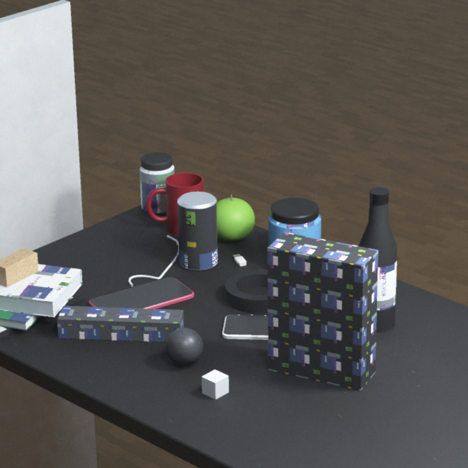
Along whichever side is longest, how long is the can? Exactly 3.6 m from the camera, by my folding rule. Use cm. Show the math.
Depth = 360.0 cm (from the question)
Edge pixels: (196, 191), (198, 270)
Span in the image = sqrt((198 - 196)^2 + (270 - 191)^2) = 79 px
Focal length ≈ 1680 px
Real span = depth * span in the image / focal length = 360.0 * 79 / 1680 = 16.9 cm
